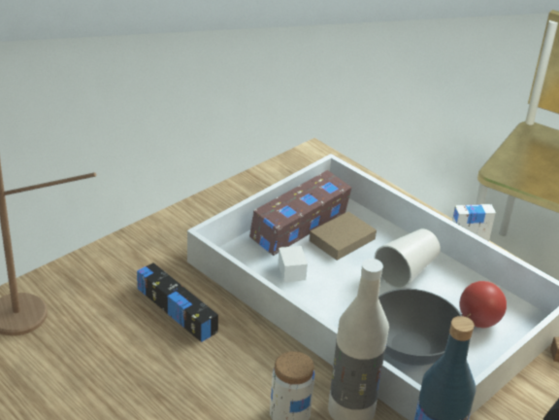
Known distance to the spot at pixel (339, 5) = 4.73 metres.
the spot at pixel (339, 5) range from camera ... 4.73 metres.
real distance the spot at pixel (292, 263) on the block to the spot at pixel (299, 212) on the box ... 0.12 metres.
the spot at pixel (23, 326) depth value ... 1.67 metres.
